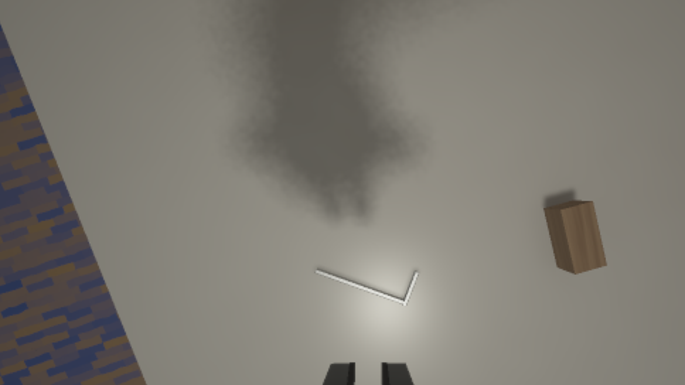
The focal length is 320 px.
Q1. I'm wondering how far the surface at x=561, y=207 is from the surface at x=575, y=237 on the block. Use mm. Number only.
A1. 22

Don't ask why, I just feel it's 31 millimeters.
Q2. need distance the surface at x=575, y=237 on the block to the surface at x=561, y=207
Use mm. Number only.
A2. 22

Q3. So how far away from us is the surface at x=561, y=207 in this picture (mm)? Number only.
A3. 208

